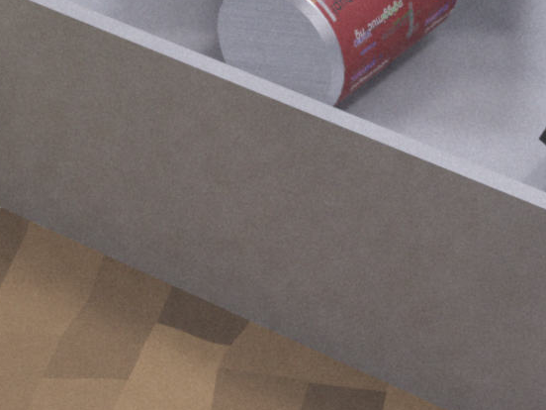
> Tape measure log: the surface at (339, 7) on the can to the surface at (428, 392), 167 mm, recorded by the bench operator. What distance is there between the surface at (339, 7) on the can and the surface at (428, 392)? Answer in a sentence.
It comes to 167 mm.
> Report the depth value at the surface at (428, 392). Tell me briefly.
837 mm from the camera.
